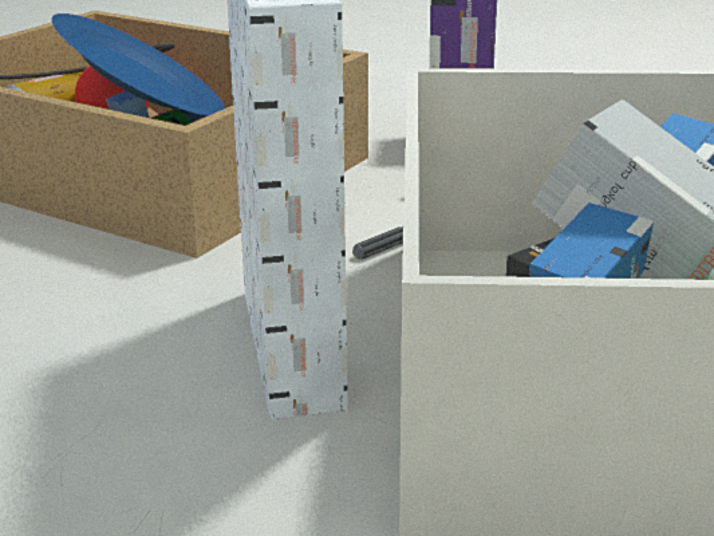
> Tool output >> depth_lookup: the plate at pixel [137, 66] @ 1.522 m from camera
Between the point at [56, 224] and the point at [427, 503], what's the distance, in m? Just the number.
0.759
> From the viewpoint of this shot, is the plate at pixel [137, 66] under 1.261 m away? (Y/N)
N
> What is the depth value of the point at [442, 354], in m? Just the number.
0.77
